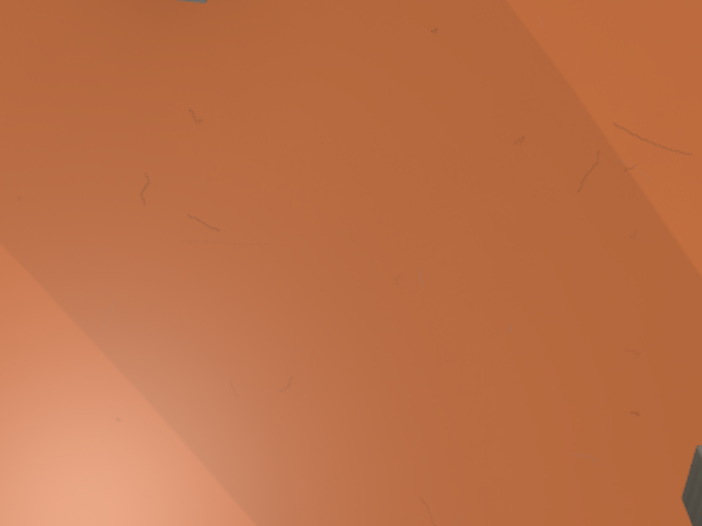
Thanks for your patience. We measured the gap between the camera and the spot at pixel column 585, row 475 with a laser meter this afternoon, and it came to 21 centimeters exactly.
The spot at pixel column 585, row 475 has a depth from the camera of 21 centimeters.
